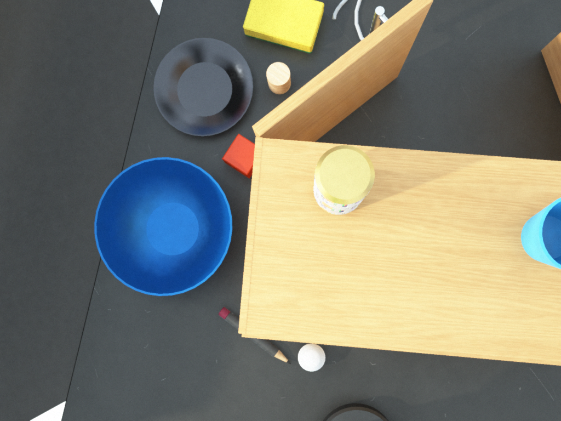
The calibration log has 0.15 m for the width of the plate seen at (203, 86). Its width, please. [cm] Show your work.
Real size = 15.0 cm (as stated)
Answer: 15.0 cm
